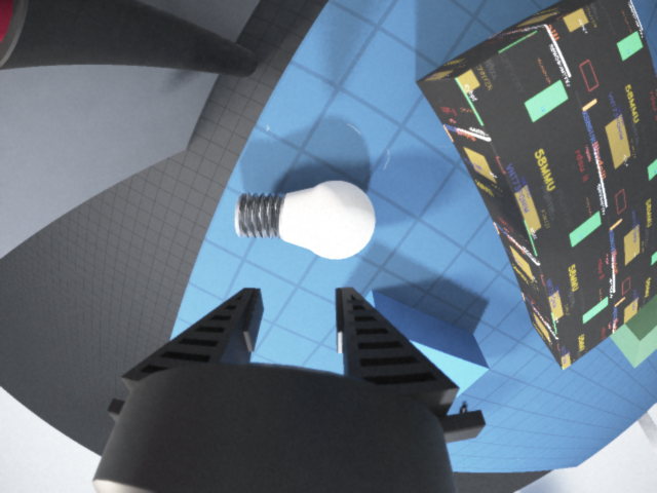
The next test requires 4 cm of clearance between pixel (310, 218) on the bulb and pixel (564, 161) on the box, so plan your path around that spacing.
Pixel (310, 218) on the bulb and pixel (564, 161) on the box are 13 cm apart.
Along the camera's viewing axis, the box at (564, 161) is 11 cm out.
